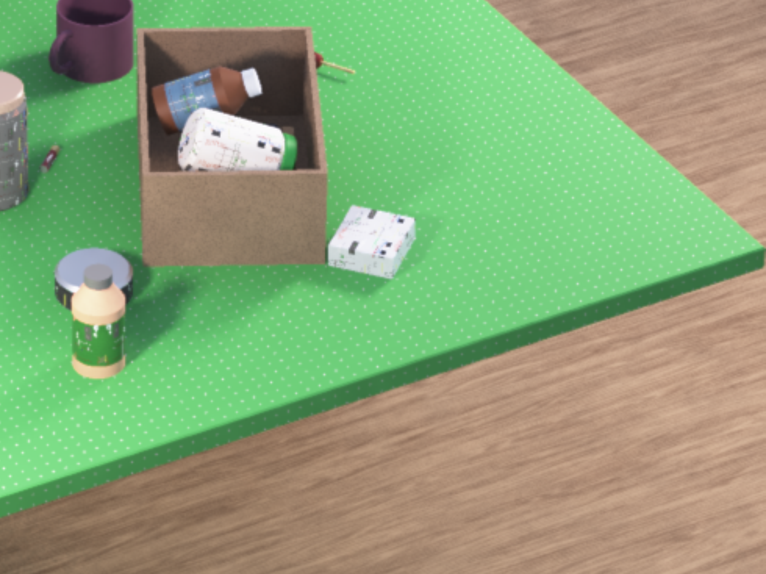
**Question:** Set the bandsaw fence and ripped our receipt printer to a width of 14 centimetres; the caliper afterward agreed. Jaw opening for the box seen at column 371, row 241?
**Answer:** 8 centimetres

